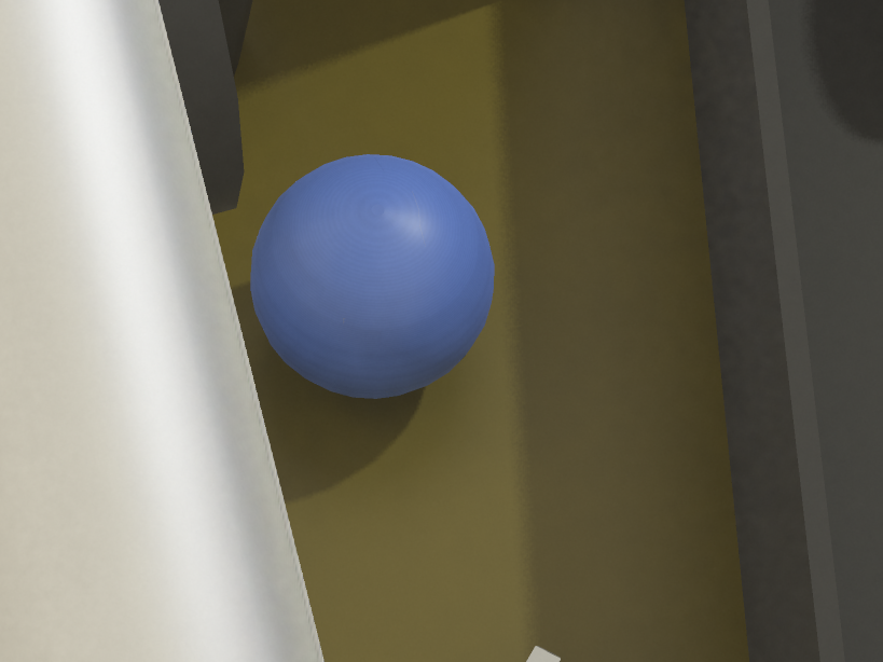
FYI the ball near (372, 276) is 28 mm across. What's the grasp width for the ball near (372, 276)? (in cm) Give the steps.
Actual size: about 2.8 cm, as given
So the width is 2.8 cm.
